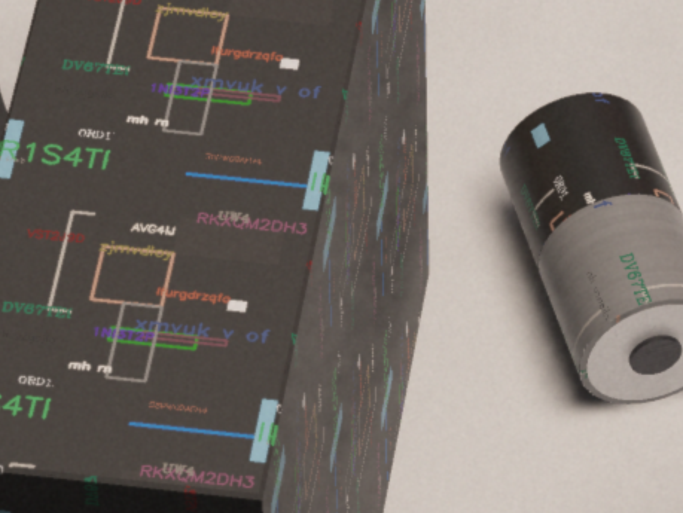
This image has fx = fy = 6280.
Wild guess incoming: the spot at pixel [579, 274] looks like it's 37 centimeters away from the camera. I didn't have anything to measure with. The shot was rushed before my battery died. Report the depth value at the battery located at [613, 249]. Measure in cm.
131.3 centimeters
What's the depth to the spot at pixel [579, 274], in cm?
131.5 centimeters
